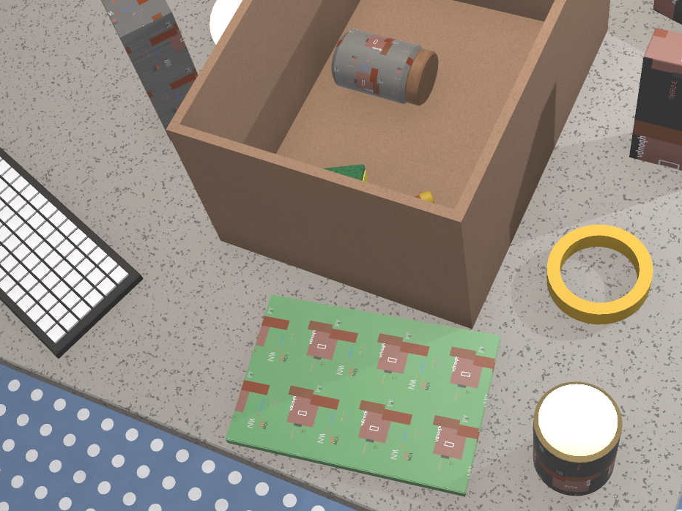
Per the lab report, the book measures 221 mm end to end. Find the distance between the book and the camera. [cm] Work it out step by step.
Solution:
Real size: about 22.1 cm (given)
Endpoints: (249, 363), (483, 416)
Apparent size = sqrt((483 - 249)^2 + (416 - 363)^2) = 240 px
Focal length: about 1120 px
Distance = focal length * real size / apparent size = 1120 * 22.1 / 240 = 103.1 cm
